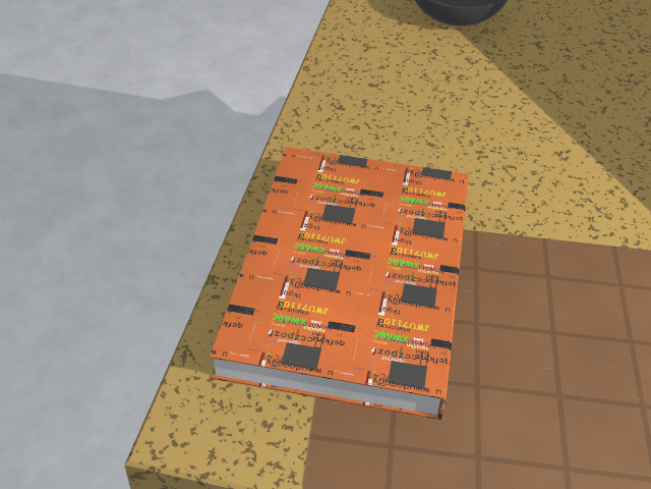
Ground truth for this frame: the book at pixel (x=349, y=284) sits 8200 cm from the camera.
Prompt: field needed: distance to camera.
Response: I think there's been a mix-up: it looks like 48.7 cm, not 8200 cm.

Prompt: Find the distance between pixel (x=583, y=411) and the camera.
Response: 45.4 cm

